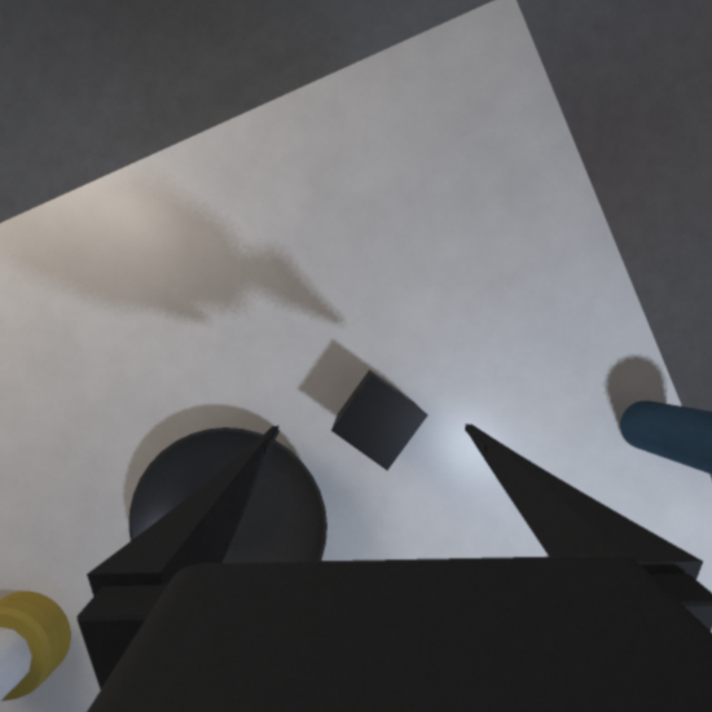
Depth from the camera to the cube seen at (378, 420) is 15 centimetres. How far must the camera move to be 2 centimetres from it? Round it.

13 centimetres.

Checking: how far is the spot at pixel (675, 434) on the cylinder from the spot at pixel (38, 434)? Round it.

43 centimetres.

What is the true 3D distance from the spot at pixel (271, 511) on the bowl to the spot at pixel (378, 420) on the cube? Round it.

11 centimetres.

